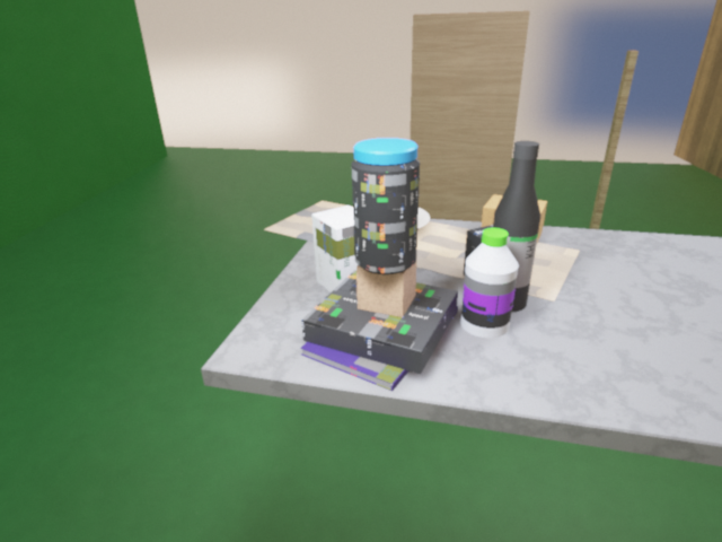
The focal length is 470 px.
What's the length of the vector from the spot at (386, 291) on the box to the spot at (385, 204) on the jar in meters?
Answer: 0.118
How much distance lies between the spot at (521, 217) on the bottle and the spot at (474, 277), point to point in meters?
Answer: 0.102
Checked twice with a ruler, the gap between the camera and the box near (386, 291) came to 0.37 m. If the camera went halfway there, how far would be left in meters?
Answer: 0.185
